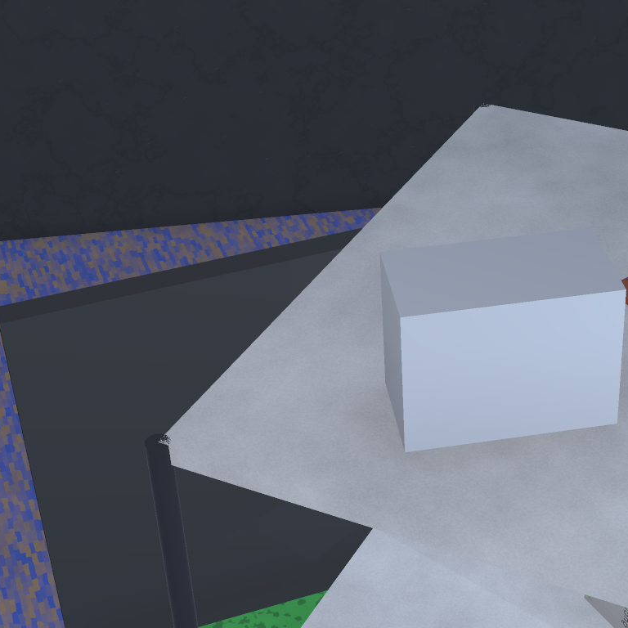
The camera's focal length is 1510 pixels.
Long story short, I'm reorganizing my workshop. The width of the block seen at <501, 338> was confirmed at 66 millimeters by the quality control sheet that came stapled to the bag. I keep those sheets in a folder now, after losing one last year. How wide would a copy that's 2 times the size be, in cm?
13.2 centimeters

